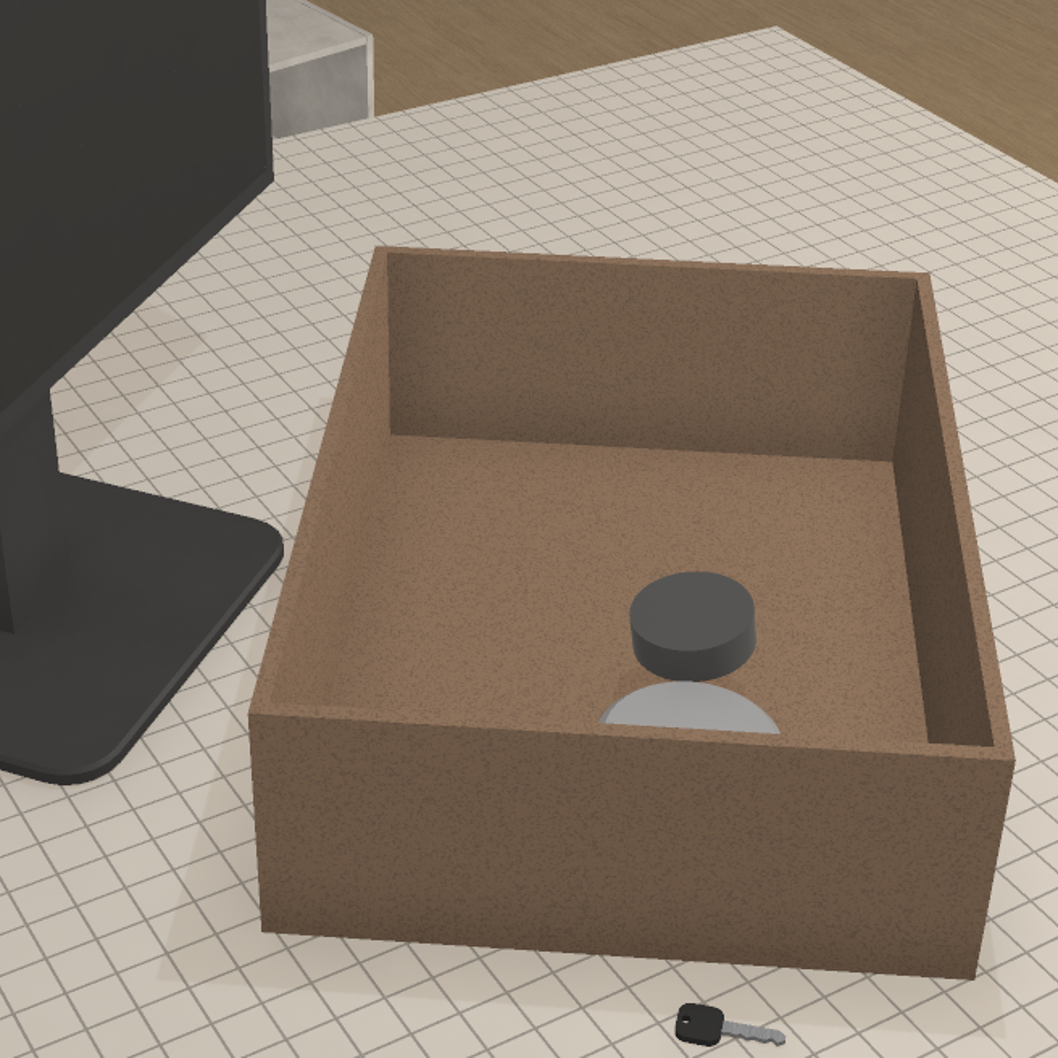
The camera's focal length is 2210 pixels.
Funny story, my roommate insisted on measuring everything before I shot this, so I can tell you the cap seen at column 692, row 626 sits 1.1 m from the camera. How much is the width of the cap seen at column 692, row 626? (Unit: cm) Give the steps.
Depth: about 110.0 cm (your figure)
Endpoints: (631, 626), (755, 626)
Size in the image = 755 - 631 = 124 px
Real size = depth * size in the image / focal length = 110.0 * 124 / 2210 = 6.2 cm
